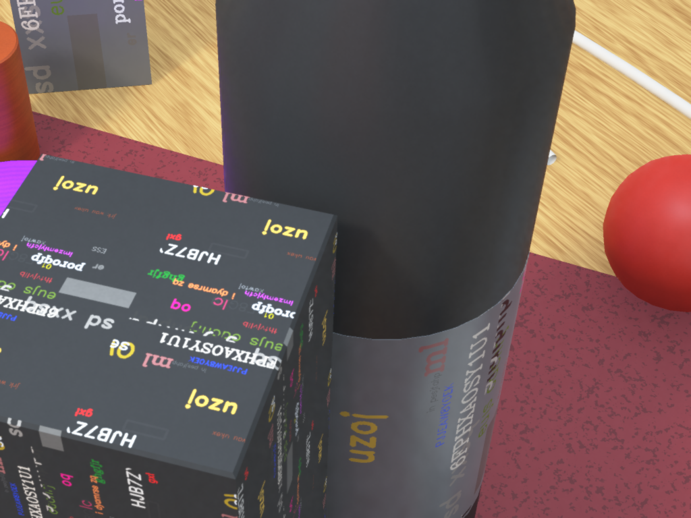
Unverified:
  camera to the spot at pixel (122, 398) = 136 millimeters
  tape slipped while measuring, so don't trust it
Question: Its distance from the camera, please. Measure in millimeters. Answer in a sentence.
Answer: The camera is separated from the spot at pixel (122, 398) by 244 millimeters.

